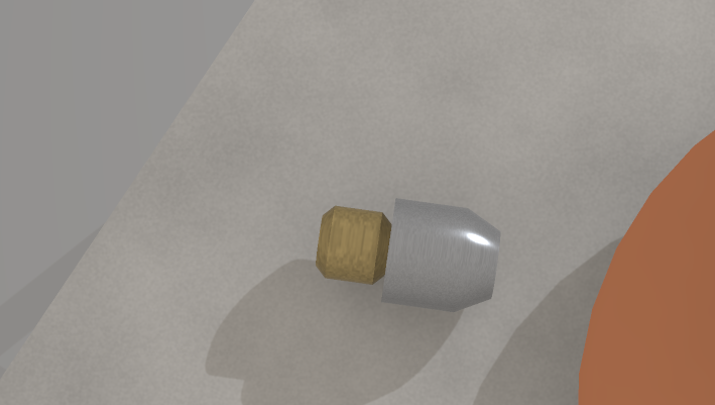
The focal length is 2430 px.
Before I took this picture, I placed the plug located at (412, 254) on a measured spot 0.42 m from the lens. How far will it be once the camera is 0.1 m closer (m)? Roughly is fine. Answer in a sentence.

Going by the figure you gave, it's 0.32 m.

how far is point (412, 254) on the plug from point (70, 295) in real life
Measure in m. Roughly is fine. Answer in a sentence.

It comes to 0.06 m.

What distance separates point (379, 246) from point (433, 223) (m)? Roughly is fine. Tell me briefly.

0.01 m

